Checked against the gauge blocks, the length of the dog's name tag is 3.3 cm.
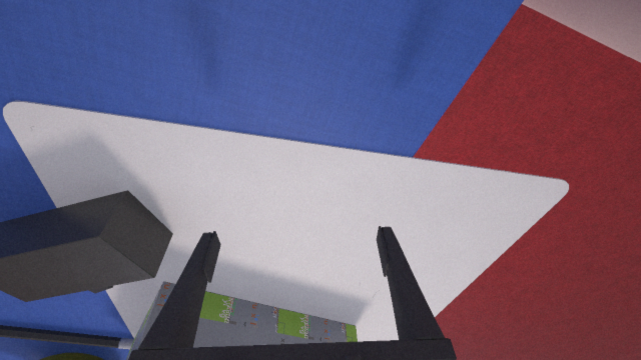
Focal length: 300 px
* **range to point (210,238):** 12.1 cm.
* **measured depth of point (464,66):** 12.1 cm.
